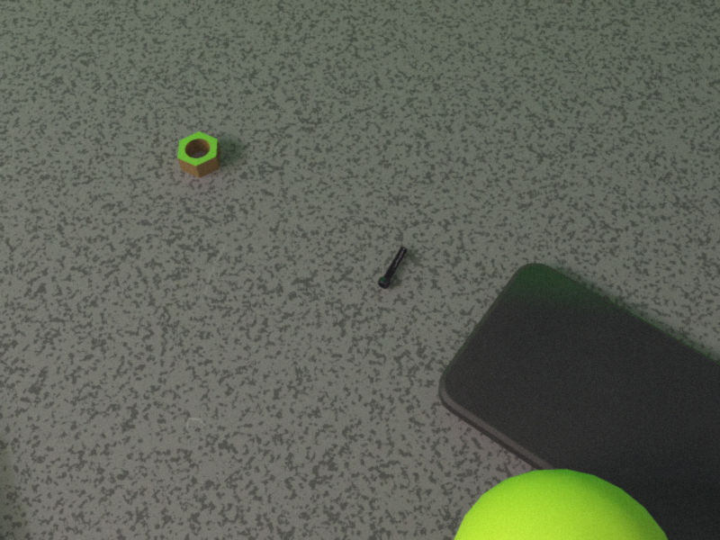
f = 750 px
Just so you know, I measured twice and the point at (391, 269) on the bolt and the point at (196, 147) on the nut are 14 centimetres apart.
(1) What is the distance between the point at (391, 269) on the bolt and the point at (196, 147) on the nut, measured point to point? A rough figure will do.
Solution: 14 centimetres
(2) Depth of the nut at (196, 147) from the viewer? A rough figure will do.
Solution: About 44 centimetres
